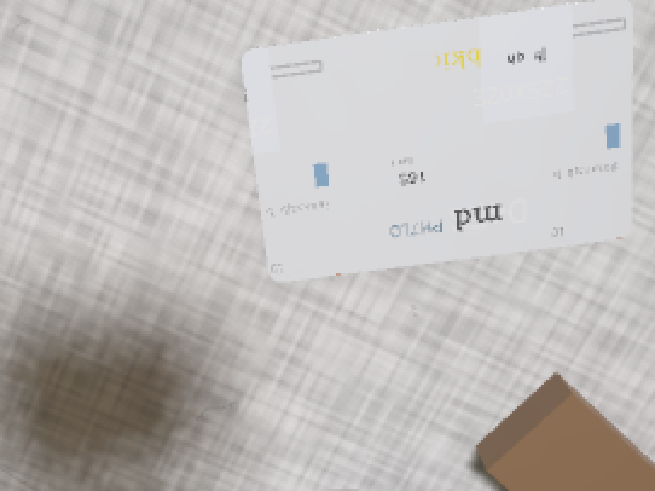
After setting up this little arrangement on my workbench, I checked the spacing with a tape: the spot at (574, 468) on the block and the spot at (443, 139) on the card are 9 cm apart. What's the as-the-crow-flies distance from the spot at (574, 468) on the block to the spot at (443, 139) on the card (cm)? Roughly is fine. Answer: 9 cm.
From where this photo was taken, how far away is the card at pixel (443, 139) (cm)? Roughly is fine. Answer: About 25 cm.
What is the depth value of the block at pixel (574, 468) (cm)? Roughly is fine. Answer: About 26 cm.
